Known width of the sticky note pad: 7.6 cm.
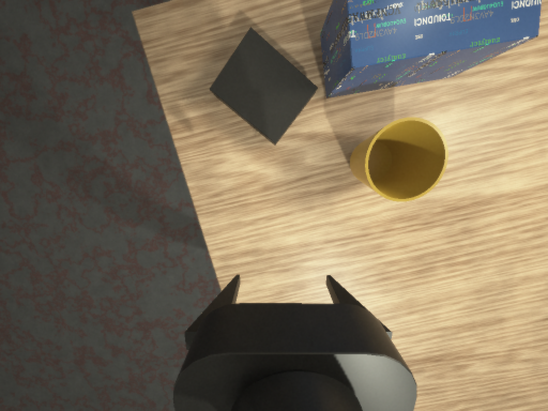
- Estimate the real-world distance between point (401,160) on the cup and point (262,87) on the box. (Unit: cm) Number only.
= 19.1
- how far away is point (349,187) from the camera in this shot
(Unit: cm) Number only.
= 29
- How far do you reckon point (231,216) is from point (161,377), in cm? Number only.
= 174.7
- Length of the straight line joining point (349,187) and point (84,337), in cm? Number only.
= 191
